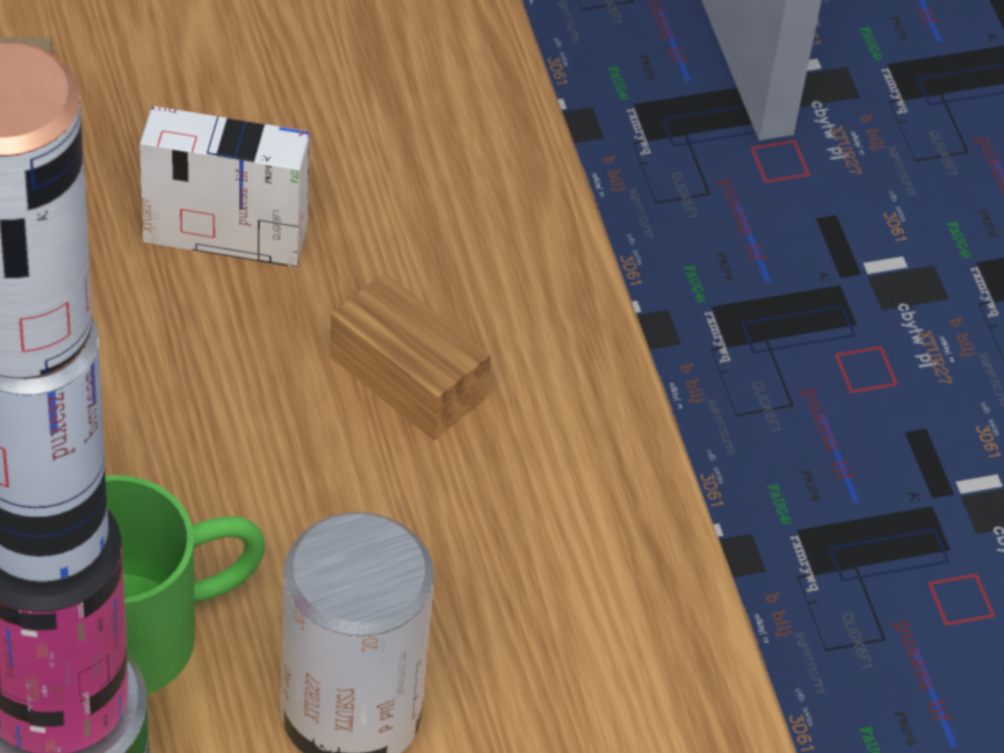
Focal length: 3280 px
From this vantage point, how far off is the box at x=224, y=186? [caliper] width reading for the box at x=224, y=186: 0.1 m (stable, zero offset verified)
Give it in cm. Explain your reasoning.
Physical size ~ 10.0 cm (as stated)
Edges: (140, 173), (306, 200)
Size in the image = sqrt((306 - 140)**2 + (200 - 173)**2) = 168 px
Distance from the camera = focal length * physical size / size in the image = 3280 * 10.0 / 168 = 195.2 cm
